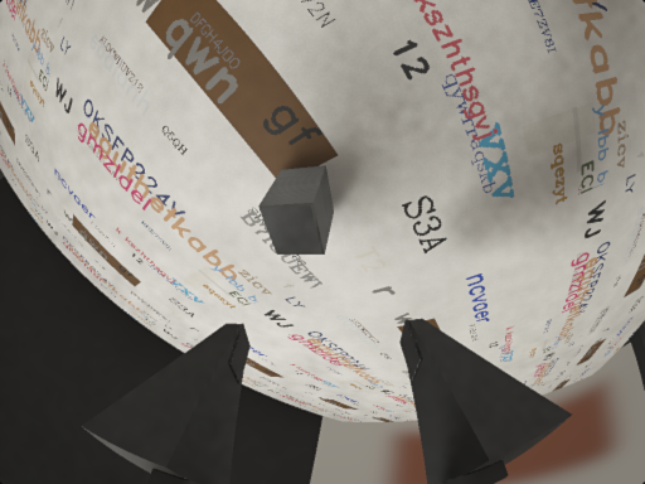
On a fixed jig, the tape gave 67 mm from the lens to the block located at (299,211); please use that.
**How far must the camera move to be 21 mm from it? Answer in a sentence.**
That comes to 46 mm.

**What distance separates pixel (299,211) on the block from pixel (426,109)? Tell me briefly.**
49 mm

